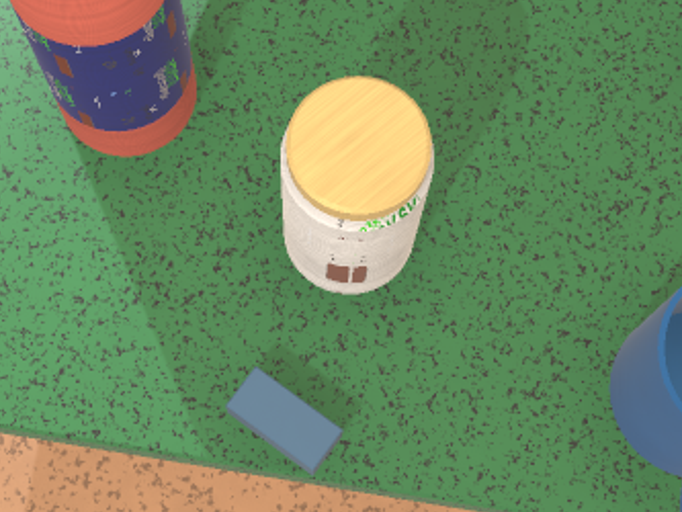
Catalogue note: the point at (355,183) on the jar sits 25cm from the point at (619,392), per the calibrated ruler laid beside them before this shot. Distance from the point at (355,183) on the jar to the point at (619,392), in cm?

25cm

